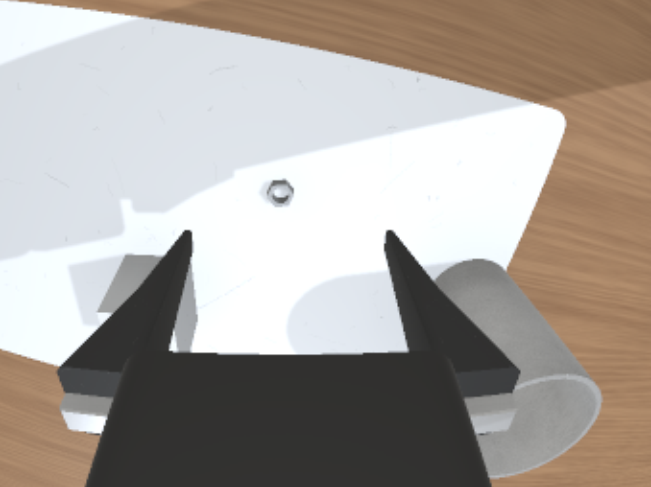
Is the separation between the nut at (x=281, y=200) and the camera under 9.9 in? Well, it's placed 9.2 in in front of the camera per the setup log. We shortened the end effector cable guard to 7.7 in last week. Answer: yes
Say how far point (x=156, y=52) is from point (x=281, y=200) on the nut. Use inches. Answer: Straight line: 3.4 in.
